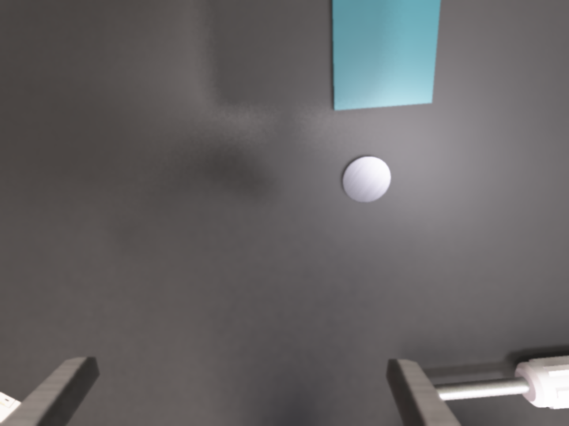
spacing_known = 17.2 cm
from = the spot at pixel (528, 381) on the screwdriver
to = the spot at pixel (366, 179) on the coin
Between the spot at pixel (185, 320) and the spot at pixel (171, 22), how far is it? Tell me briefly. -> 16.9 cm
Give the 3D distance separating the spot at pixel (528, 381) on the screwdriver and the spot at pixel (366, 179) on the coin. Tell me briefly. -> Based on your figure, 17.2 cm.
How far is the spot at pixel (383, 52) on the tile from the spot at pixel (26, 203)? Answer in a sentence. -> It comes to 20.5 cm.
